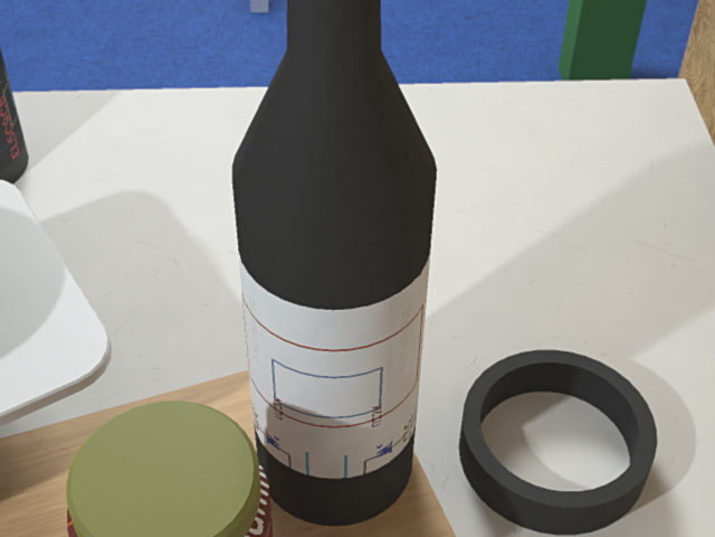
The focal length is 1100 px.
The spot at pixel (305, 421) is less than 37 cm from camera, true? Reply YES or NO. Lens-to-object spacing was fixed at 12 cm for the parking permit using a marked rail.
NO
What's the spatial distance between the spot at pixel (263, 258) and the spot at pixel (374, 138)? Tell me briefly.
About 6 cm, straight-line.
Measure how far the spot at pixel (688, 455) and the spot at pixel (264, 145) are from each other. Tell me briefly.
I get 29 cm.
